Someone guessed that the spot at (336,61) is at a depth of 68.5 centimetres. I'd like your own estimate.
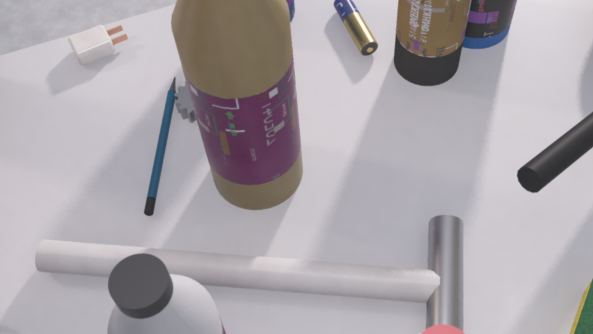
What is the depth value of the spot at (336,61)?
71.1 centimetres
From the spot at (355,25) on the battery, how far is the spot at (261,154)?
20.6 centimetres
